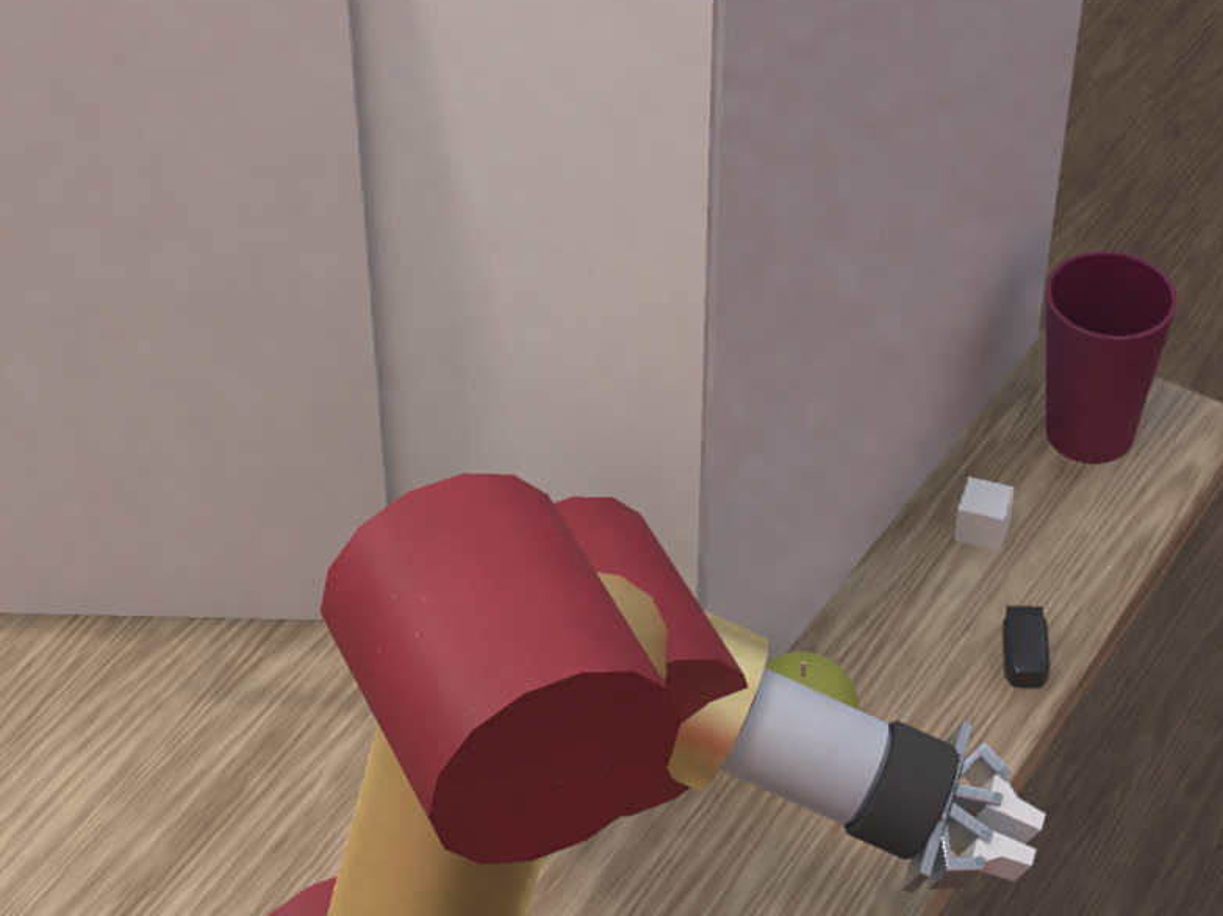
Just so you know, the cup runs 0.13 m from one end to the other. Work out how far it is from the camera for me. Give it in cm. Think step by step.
Physical size = 13.0 cm (as stated)
Edge pixels: (1060, 454), (1124, 253)
Size in the image = sqrt((1124 - 1060)^2 + (454 - 253)^2) = 211 px
Focal length ≈ 3040 px
Distance from the camera = focal length * physical size / size in the image = 3040 * 13.0 / 211 = 187.3 cm
